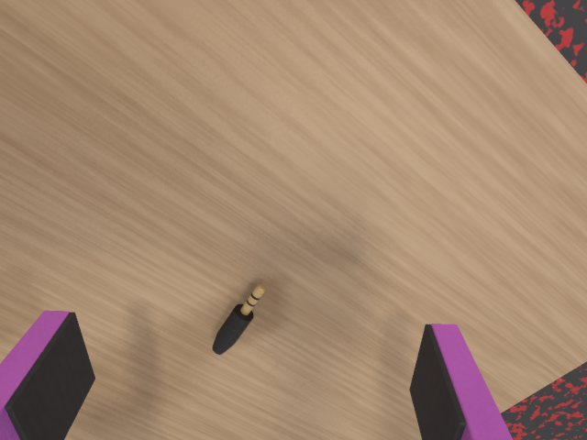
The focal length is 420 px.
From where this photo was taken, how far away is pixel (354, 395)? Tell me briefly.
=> Approximately 7.3 inches.
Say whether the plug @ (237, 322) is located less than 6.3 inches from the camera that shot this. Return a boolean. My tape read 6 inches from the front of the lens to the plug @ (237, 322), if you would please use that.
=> True.
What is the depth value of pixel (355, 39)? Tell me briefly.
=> 4.4 inches.
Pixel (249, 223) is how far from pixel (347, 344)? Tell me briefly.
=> It comes to 2.6 inches.
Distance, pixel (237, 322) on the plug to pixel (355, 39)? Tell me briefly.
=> It comes to 4 inches.
